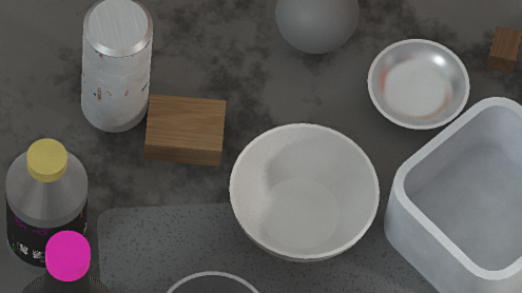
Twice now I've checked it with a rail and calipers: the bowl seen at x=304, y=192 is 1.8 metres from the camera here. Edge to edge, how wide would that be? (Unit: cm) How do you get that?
Distance = 180.0 cm (from the question)
Endpoints: (230, 192), (379, 192)
Span in the image = 379 - 230 = 149 px
Focal length ≈ 2950 px
True span = distance * span in the image / focal length = 180.0 * 149 / 2950 = 9.1 cm
